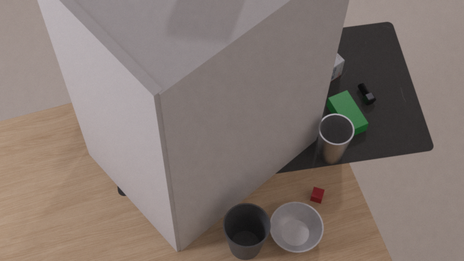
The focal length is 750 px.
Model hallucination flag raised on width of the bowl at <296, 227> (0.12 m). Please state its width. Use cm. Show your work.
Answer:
Depth ≈ 150.5 cm
Edges: (270, 227), (323, 227)
Span in pixels = 323 − 270 = 53 px
True span = depth × span in pixels ÷ focal length = 150.5 × 53 ÷ 750 = 10.6 cm
